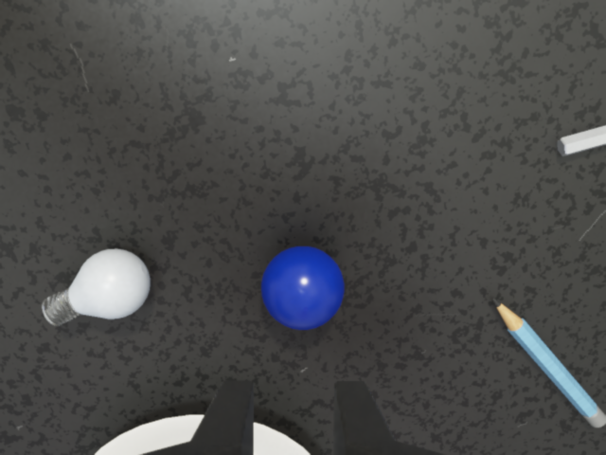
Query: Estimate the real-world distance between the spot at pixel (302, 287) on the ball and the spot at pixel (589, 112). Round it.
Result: 15 cm
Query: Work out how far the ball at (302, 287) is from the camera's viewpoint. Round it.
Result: 22 cm
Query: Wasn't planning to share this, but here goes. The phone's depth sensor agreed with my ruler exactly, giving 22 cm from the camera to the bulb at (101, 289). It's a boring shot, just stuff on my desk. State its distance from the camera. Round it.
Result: 22 cm
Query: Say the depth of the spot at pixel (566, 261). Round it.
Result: 26 cm
